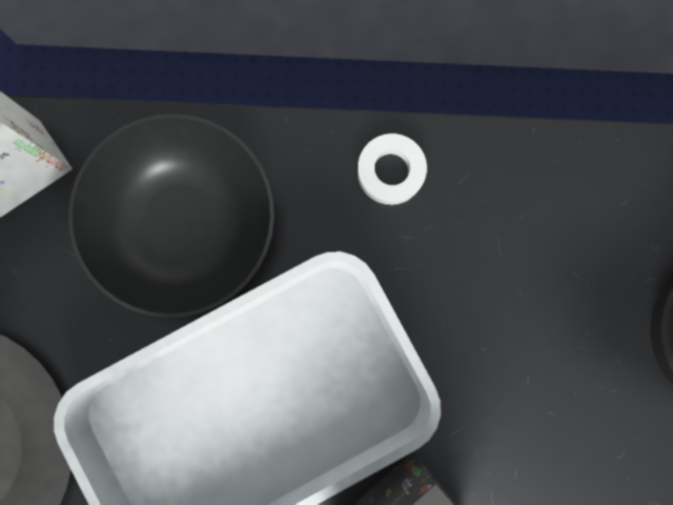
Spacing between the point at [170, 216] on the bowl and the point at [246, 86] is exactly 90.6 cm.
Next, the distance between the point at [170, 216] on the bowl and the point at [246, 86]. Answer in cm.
90.6 cm.
